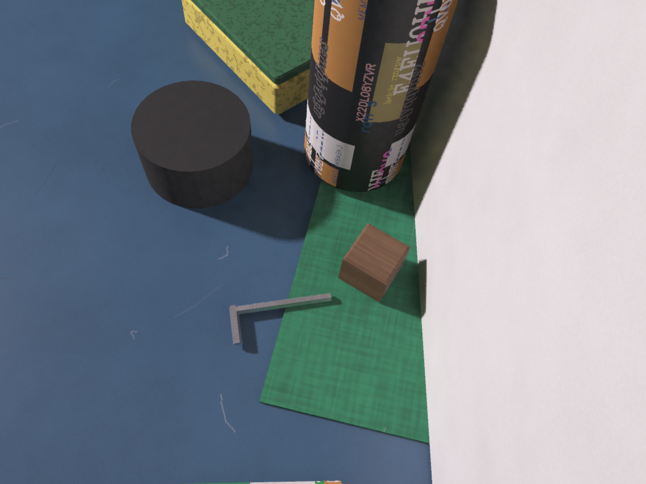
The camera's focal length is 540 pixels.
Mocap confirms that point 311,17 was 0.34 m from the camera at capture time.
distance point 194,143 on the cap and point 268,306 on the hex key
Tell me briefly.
I get 0.095 m.

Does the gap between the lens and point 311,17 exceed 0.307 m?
yes

